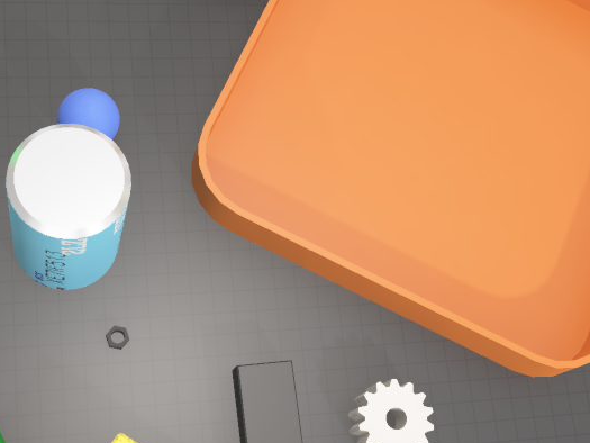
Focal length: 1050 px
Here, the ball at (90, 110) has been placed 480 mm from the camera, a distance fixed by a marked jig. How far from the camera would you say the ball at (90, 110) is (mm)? 480
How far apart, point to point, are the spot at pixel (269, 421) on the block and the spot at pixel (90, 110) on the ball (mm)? 162
